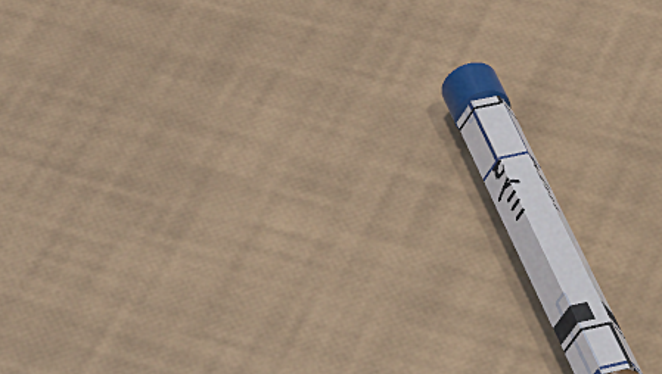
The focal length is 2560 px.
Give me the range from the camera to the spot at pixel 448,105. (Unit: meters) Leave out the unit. 0.397
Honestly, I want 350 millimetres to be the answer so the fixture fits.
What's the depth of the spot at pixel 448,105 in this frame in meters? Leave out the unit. 0.397
